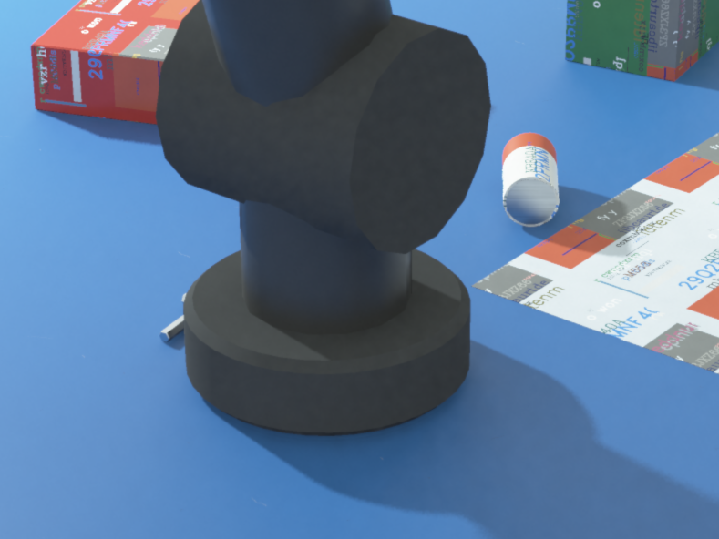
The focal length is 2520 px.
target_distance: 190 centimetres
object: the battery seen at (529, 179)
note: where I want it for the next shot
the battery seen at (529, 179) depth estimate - 117 centimetres
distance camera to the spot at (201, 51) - 99.2 centimetres
